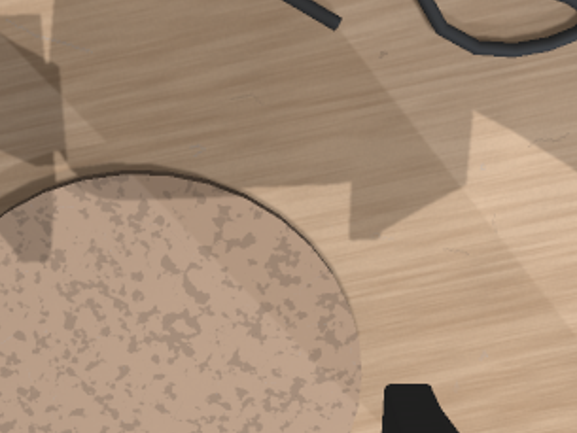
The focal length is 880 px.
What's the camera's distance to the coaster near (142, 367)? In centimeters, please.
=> 20.5
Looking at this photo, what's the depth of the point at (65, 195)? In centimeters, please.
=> 19
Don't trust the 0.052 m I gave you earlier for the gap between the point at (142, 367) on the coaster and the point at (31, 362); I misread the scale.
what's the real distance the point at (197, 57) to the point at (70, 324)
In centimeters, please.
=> 6.6
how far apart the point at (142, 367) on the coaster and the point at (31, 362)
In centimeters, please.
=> 2.6
